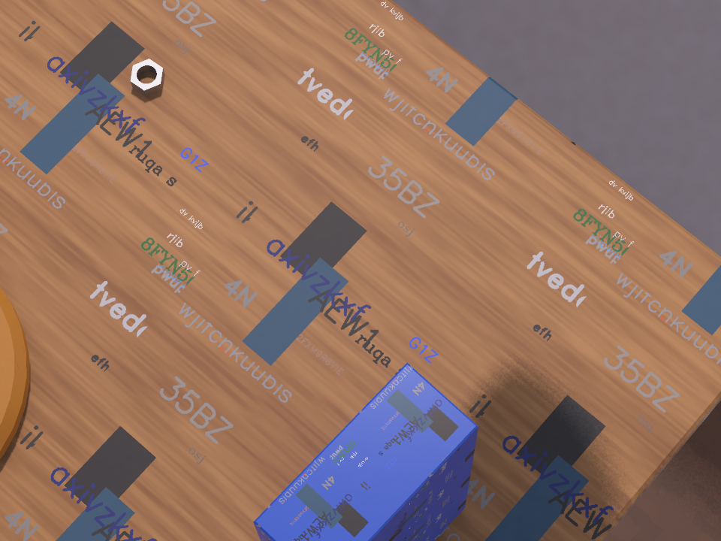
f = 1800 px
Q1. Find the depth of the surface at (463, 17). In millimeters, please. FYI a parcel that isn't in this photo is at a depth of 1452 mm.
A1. 1748 mm

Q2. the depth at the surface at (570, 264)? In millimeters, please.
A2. 923 mm

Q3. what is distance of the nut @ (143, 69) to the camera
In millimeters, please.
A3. 959 mm

